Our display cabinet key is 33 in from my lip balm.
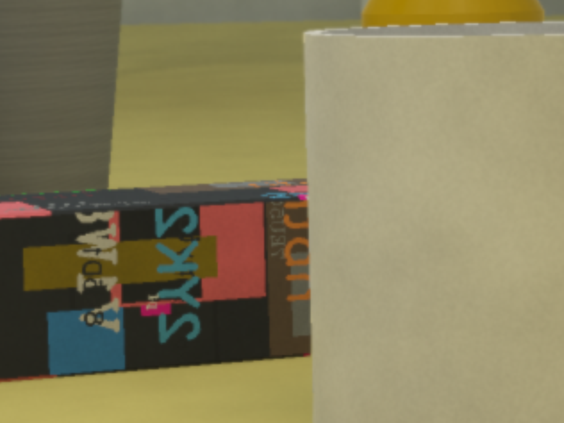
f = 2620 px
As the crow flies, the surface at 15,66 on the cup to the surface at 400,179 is 12.3 in.
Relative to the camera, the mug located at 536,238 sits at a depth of 18.3 in.
